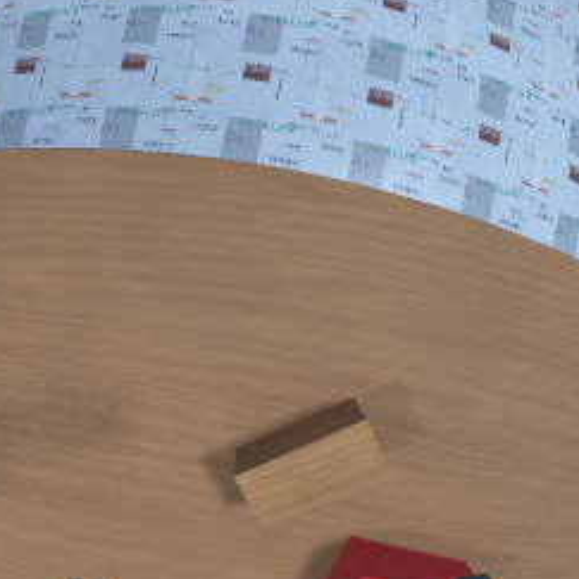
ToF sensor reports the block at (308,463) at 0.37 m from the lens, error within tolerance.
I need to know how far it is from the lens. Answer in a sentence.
The range from the camera to the block at (308,463) is 0.37 m.

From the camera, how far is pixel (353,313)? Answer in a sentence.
The distance from the camera to pixel (353,313) is 0.423 m.

